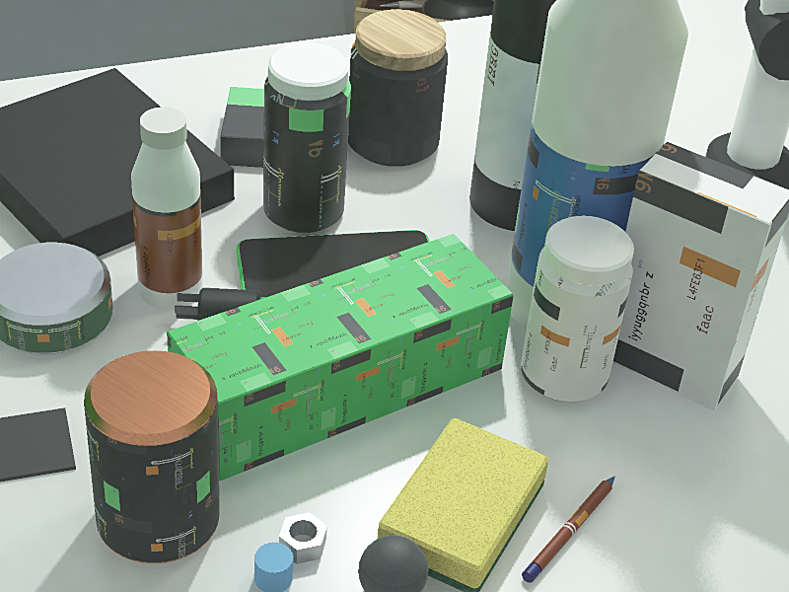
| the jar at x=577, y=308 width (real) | 59 mm |
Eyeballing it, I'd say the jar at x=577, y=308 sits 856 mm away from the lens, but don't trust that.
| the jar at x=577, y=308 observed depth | 930 mm |
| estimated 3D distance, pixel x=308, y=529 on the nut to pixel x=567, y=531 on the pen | 158 mm |
